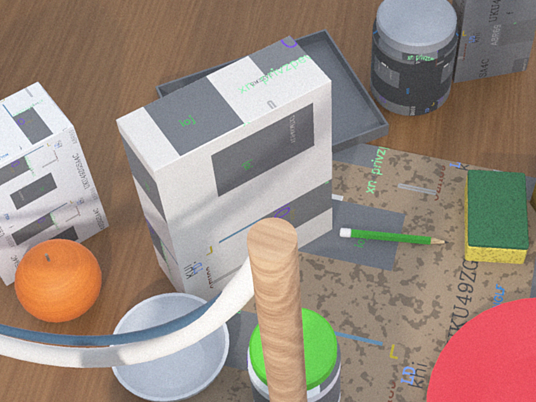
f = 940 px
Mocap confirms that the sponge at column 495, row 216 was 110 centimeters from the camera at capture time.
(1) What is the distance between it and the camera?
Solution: According to the information above, 110 centimeters.
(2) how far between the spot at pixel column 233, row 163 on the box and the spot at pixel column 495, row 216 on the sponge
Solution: 34.5 centimeters
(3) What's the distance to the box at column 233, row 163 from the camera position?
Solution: 91.3 centimeters.
